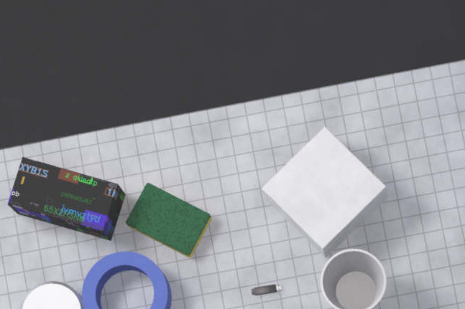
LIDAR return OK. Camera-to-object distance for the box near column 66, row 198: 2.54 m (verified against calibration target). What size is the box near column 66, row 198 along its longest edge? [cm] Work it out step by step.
Depth ≈ 254.0 cm (your figure)
Edges: (14, 183), (119, 213)
Apparent span = √((119 - 14)² + (213 - 183)²) = 109 px
Focal length ≈ 2430 px
Real span = depth · apparent span / focal length = 254.0 · 109 / 2430 = 11.4 cm
